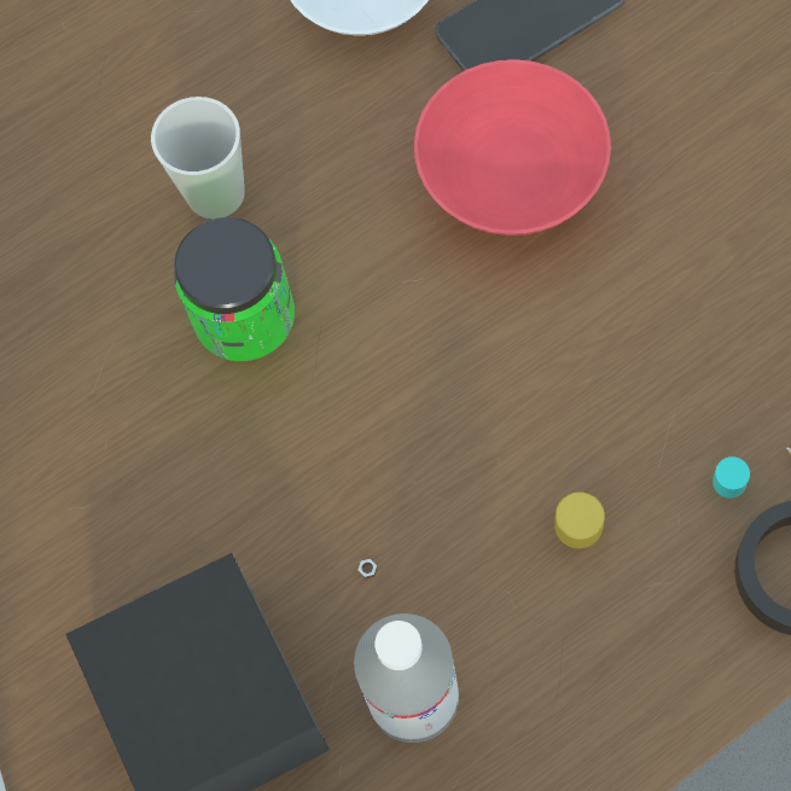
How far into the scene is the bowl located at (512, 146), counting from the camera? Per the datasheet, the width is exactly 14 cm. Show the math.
Real size ~ 14.0 cm (from the question)
Opposite edges: (447, 211), (578, 81)
Apparent size = sqrt((578 - 447)**2 + (211 - 81)**2) = 185 px
Focal length ~ 1770 px
Distance = focal length * real size / apparent size = 1770 * 14.0 / 185 = 133.9 cm
